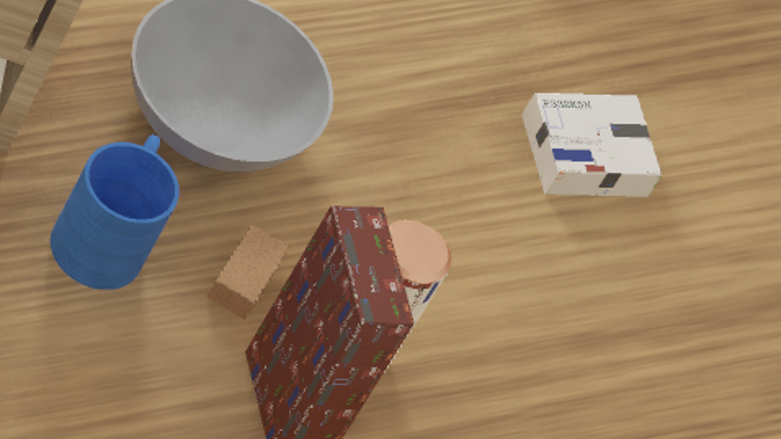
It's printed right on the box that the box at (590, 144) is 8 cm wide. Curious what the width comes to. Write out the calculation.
Real size = 8.0 cm (from the question)
Answer: 8.0 cm
